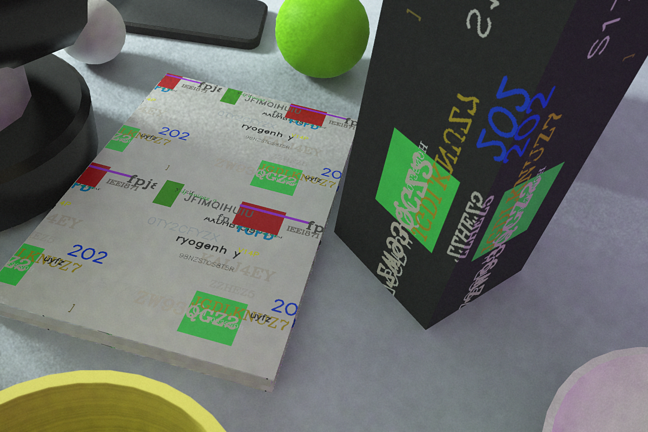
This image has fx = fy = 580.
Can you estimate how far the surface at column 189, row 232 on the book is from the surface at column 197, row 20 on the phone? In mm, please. 216 mm.
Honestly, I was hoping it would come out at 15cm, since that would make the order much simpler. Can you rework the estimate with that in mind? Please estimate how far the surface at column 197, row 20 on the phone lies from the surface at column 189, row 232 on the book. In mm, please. 216 mm.
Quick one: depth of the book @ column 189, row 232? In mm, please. 276 mm.
